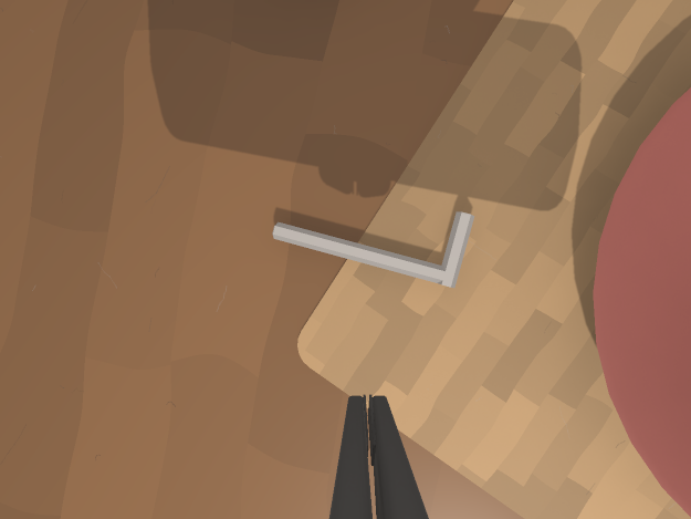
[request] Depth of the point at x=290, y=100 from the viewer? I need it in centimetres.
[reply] 20.4 centimeters
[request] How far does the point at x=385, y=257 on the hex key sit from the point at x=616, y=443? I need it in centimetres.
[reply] 11.6 centimeters
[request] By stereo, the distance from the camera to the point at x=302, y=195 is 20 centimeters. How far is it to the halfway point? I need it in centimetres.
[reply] 10 centimeters
